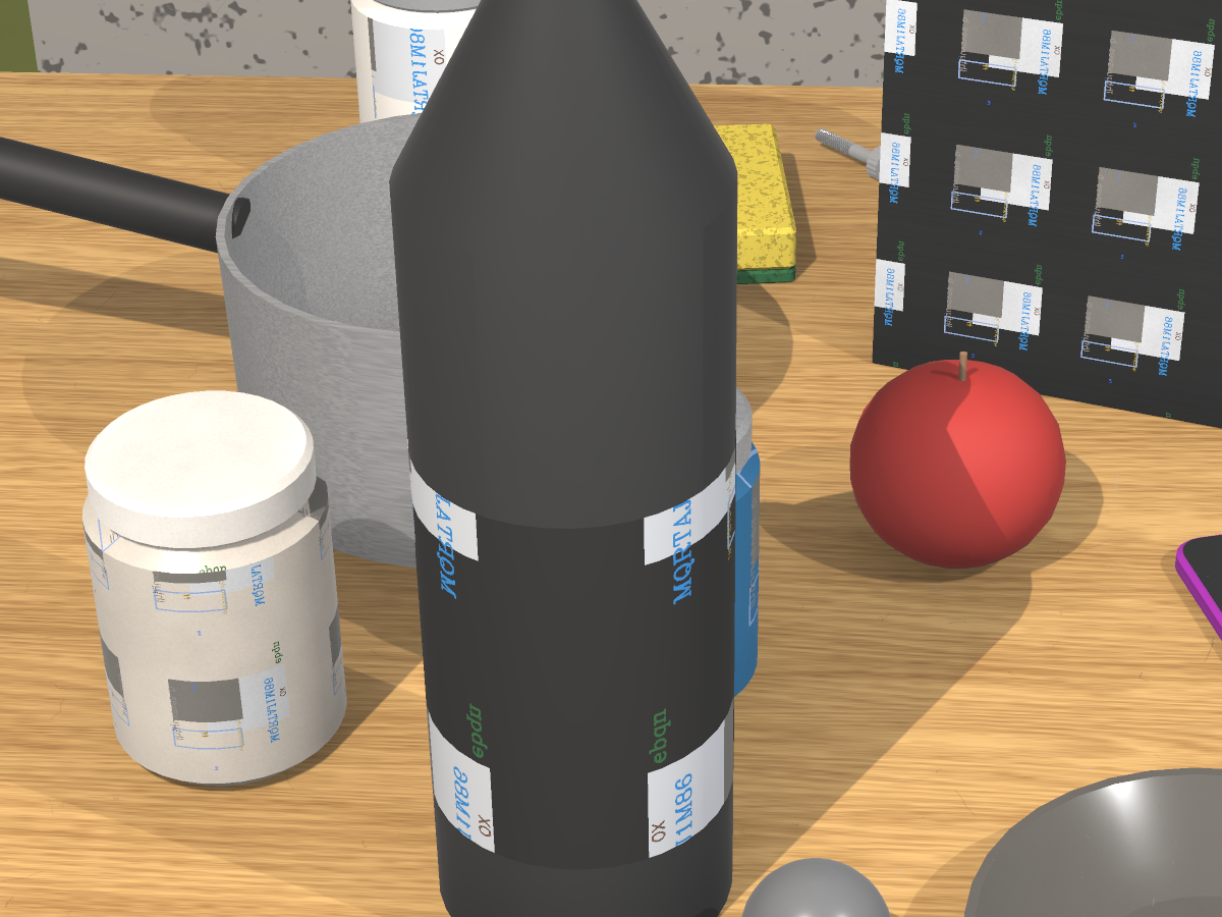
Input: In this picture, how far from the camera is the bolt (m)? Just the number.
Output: 1.184
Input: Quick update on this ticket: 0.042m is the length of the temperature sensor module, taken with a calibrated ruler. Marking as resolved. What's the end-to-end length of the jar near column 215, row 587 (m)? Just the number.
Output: 0.122
